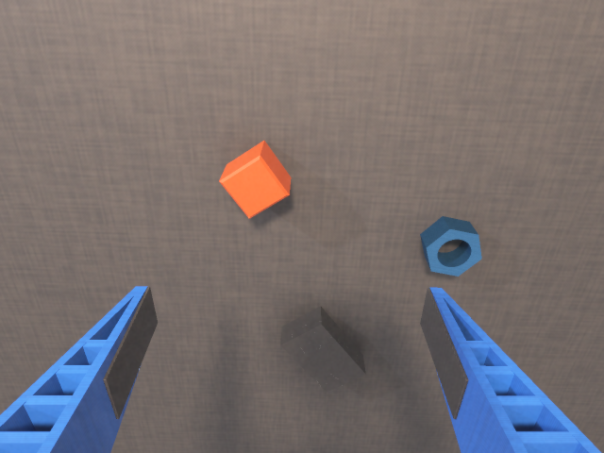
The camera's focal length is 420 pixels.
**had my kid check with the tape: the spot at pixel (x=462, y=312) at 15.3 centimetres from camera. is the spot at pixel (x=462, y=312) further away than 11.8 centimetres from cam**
yes

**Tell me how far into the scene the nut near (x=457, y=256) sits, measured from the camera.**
32.4 centimetres

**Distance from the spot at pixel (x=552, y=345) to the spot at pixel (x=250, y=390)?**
28.3 centimetres

